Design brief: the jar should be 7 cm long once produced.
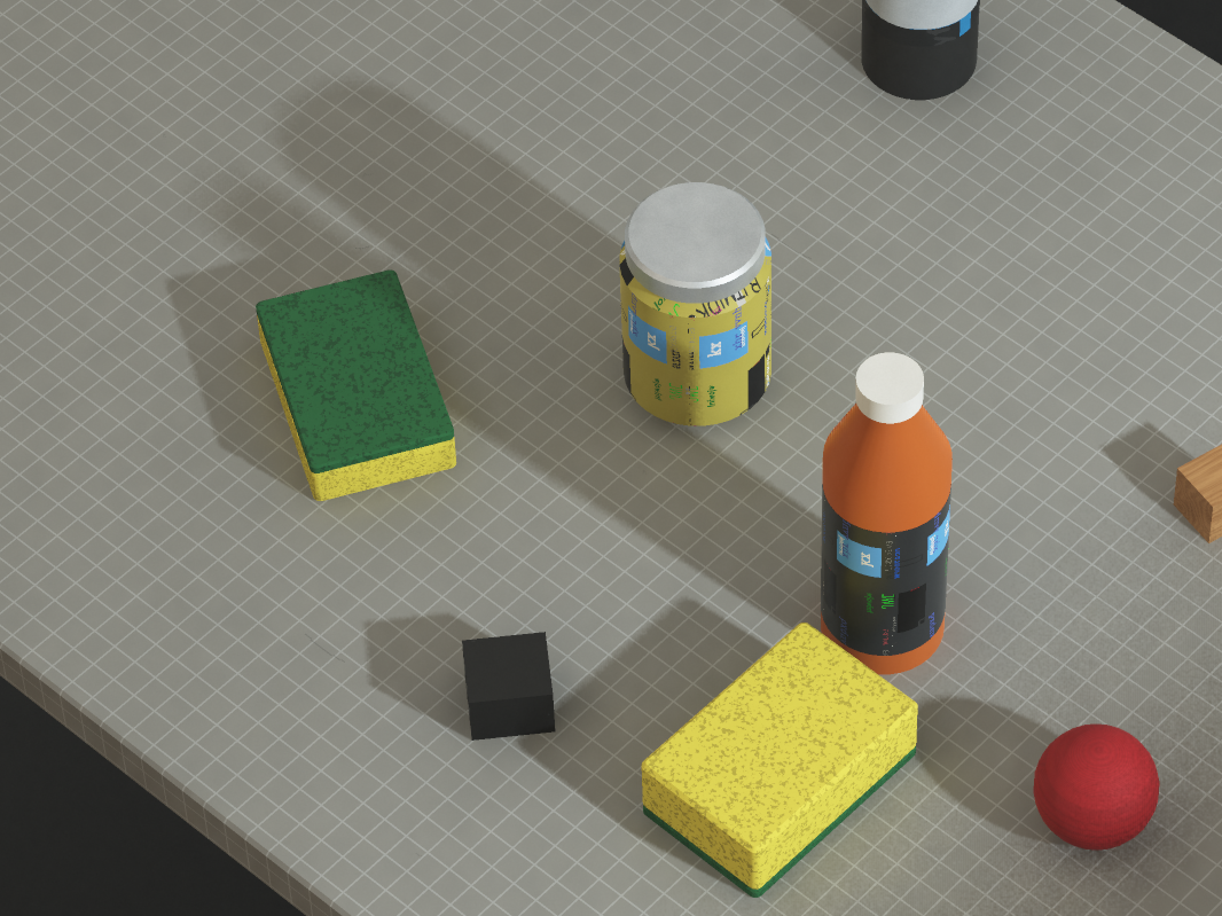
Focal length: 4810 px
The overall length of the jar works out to 12 cm.
